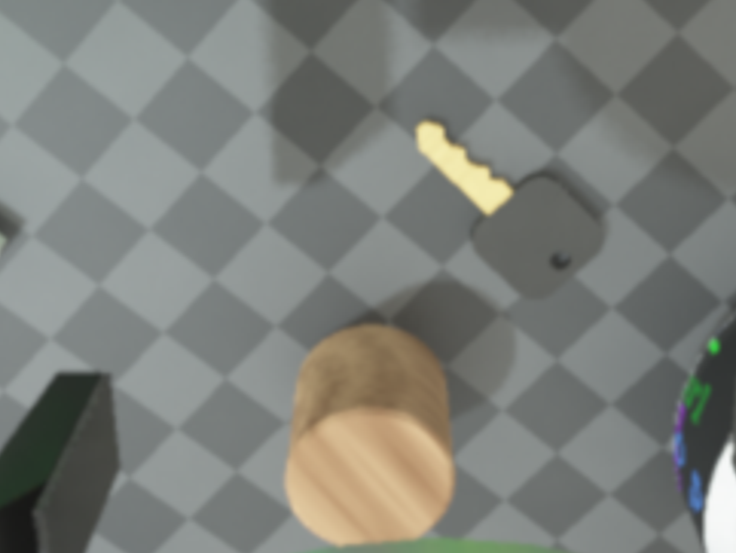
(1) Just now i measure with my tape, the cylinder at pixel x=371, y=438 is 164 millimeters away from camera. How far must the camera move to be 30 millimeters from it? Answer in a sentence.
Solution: That comes to 134 millimeters.
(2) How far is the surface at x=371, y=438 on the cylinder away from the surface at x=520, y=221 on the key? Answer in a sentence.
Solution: From the surface at x=371, y=438 on the cylinder to the surface at x=520, y=221 on the key it is 38 millimeters.
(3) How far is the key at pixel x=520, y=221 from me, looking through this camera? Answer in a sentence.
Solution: The distance between the lens and the key at pixel x=520, y=221 is 174 millimeters.
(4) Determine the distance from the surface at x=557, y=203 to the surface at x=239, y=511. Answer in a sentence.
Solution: The distance from the surface at x=557, y=203 to the surface at x=239, y=511 is 73 millimeters.
